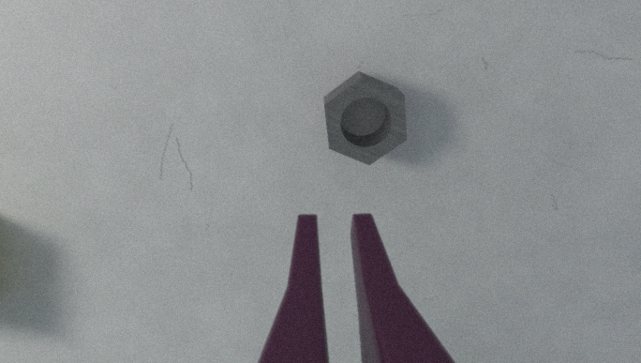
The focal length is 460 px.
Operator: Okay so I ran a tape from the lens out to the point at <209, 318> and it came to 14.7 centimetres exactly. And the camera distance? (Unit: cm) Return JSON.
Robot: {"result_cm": 14.7}
